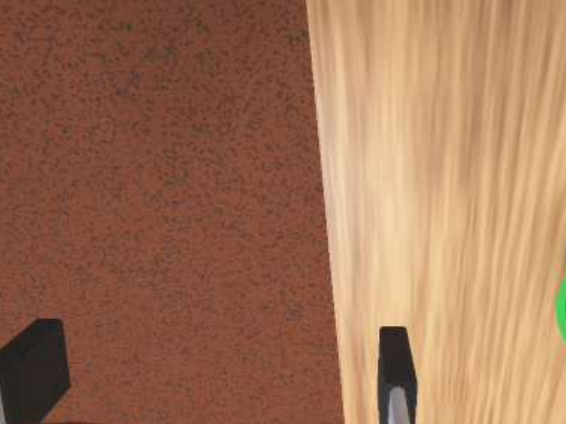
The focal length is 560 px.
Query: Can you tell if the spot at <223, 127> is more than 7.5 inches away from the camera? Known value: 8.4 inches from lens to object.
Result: yes
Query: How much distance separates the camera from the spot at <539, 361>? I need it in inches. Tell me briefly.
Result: That's 9.8 inches.
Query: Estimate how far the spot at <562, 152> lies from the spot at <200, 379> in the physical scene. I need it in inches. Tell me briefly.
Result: Straight line: 8.3 inches.
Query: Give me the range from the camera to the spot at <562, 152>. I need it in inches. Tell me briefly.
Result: The depth is 7.5 inches.
